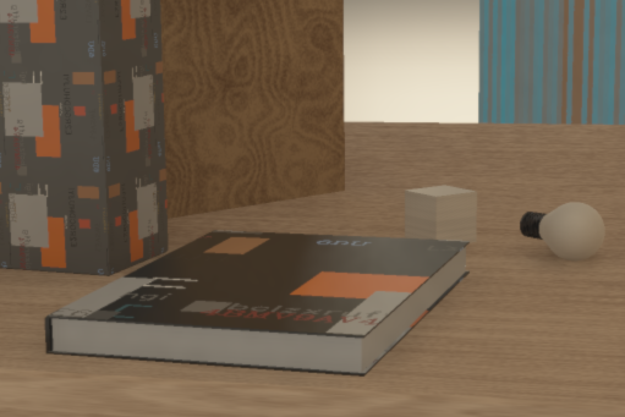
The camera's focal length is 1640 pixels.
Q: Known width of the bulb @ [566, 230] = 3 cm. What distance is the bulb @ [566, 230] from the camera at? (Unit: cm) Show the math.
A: Real span: about 3.0 cm (as stated)
Endpoints: (538, 239), (603, 225)
Span in the image = sqrt((603 - 538)^2 + (239 - 225)^2) = 66 px
Distance from the camera = focal length * real span / span in the image = 1640 * 3.0 / 66 = 74.5 cm
